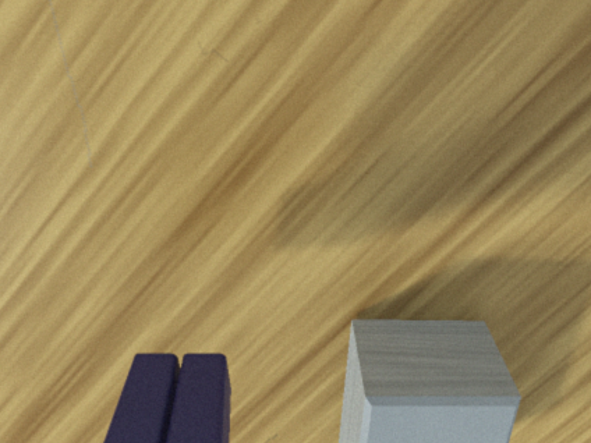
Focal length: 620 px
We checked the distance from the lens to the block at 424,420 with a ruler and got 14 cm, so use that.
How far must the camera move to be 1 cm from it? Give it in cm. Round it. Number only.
13
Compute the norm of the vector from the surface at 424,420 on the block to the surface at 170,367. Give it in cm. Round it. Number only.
6
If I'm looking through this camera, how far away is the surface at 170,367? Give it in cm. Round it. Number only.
12
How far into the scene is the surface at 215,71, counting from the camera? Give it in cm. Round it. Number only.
13
